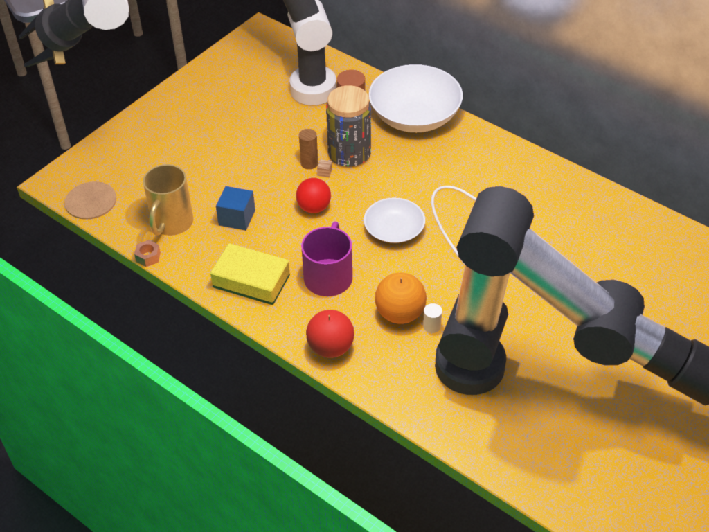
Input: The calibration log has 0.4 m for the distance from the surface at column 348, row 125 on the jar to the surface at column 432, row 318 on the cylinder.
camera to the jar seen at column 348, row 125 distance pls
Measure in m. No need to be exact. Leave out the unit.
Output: 1.9
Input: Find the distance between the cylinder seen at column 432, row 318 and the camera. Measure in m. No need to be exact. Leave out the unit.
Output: 1.7
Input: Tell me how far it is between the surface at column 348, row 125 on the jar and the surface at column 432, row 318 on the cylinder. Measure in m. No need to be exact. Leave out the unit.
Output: 0.4
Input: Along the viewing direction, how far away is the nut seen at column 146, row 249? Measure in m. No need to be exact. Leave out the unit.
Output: 1.8
